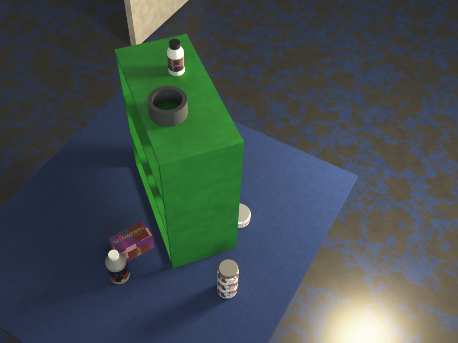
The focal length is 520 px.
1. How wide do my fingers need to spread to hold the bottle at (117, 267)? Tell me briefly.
I'd say 0.06 meters.
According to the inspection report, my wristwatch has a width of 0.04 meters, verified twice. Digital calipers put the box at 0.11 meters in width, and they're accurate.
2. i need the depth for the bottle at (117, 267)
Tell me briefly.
It's 1.47 meters away.
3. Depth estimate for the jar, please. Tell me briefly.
1.42 meters.
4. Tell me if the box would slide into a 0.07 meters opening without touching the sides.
No.
